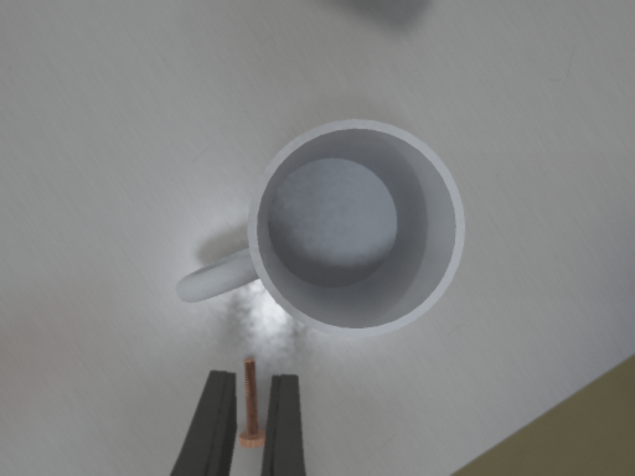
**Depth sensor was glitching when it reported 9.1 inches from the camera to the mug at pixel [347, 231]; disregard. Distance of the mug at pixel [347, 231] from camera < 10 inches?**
no

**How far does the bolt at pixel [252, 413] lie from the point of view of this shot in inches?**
11.6 inches

